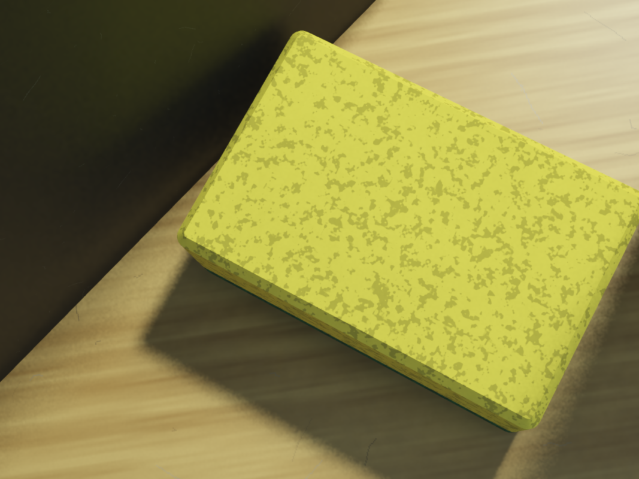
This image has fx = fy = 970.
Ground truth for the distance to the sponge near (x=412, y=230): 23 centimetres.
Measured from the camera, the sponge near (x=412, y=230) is 23 centimetres away.
